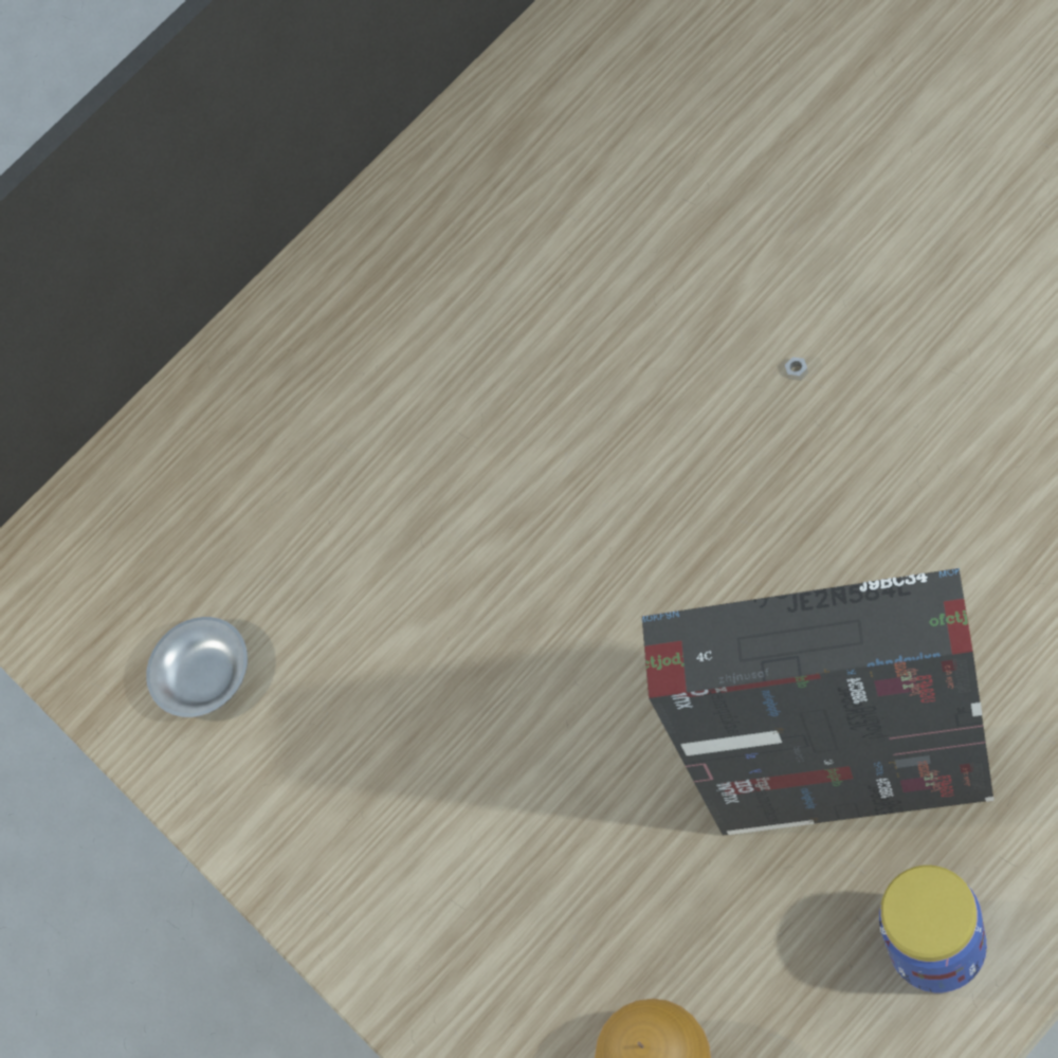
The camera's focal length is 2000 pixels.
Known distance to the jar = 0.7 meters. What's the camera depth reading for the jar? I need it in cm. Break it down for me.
Depth: about 70.0 cm (as stated)
Answer: 70.0 cm
